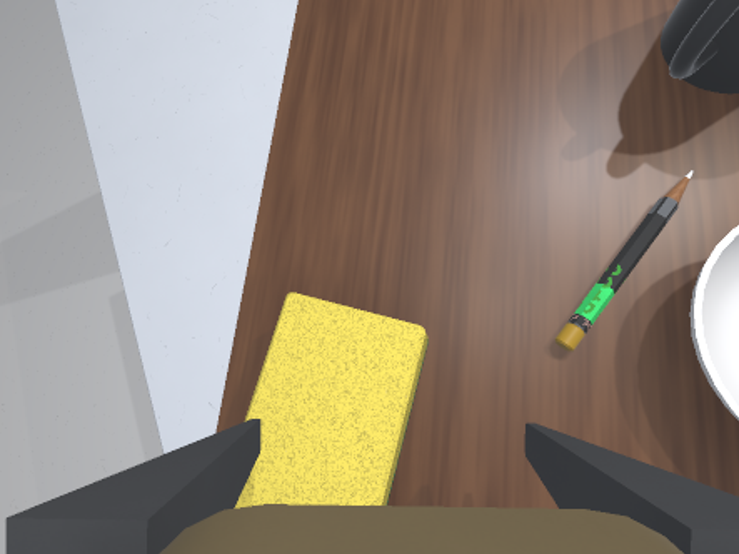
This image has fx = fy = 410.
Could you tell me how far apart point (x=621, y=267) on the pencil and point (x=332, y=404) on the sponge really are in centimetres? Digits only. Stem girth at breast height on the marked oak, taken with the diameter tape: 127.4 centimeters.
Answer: 16.4
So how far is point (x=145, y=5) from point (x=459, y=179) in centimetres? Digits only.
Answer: 31.1
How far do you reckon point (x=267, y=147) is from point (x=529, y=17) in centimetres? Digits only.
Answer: 19.7
